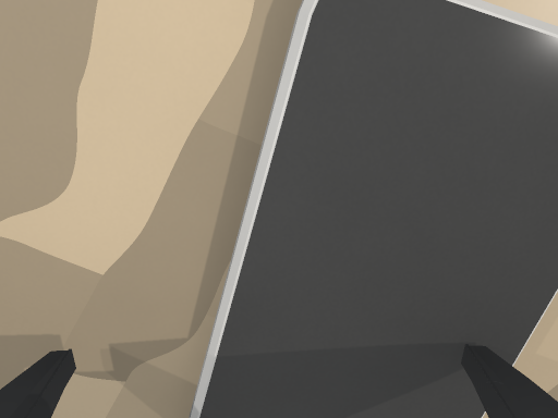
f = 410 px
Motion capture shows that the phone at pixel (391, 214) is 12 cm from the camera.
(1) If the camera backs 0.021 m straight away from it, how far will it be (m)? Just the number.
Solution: 0.141
